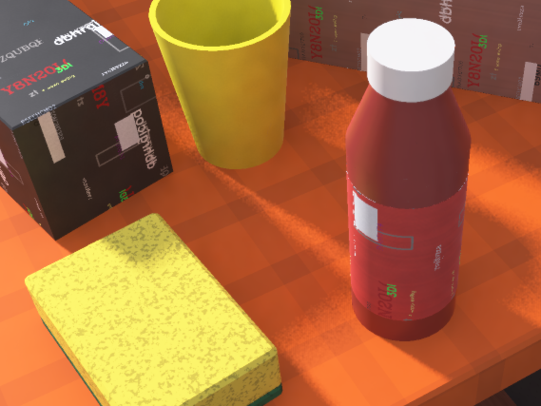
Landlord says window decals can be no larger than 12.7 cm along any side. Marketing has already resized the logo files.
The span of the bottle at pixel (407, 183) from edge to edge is 4.5 cm.
